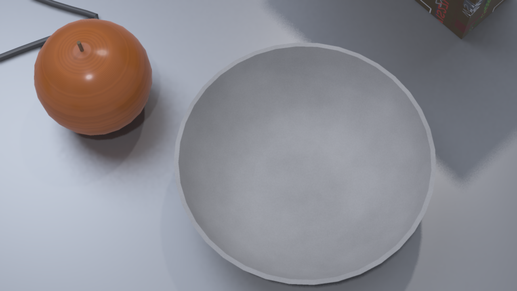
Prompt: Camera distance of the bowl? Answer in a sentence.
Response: That's 58.8 cm.

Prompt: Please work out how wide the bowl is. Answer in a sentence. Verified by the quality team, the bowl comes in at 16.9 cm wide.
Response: You said it's 16.9 cm.

